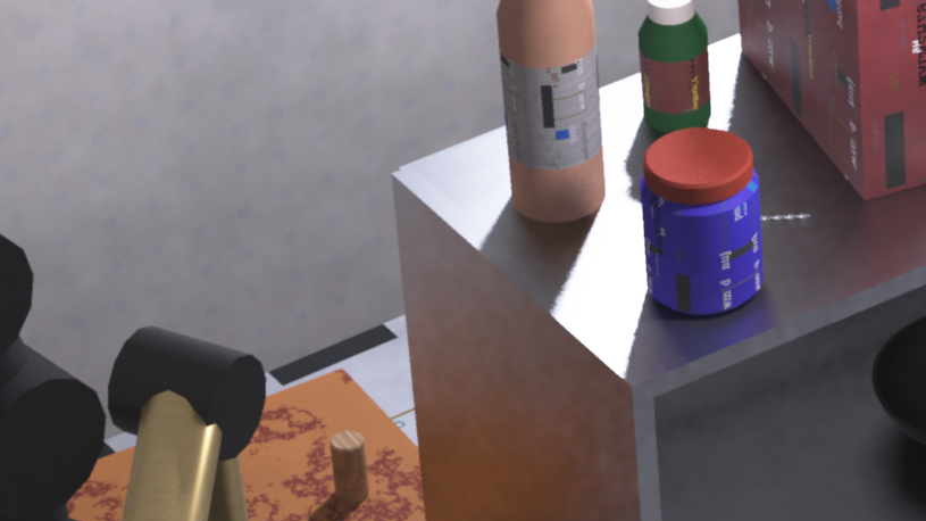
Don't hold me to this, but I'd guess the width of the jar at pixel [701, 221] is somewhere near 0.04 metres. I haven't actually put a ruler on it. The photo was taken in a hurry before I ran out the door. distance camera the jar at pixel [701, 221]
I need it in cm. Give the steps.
True size ≈ 7.1 cm
Opposite edges: (642, 224), (759, 217)
Size in pixels = √((759 - 642)² + (224 - 217)²) = 117 px
Focal length ≈ 5470 px
Depth = focal length × true size / size in pixels = 5470 × 7.1 / 117 = 331.9 cm
